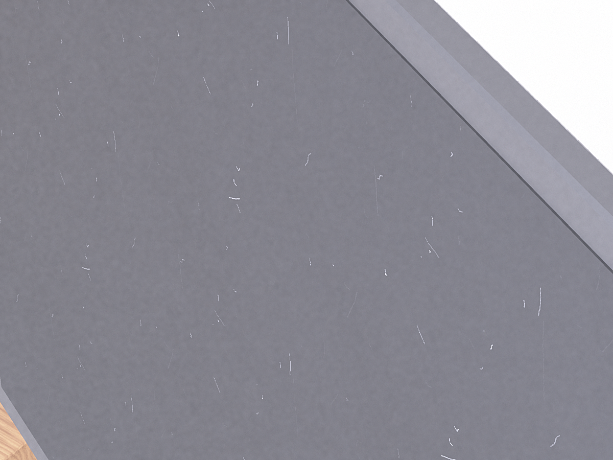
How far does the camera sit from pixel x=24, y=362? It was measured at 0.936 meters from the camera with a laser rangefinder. 0.936 meters, going by the figure you gave.
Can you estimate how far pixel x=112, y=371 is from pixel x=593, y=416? I get 0.342 meters.
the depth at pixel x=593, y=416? Depth: 0.515 meters.
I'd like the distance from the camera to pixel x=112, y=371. That's 0.831 meters.
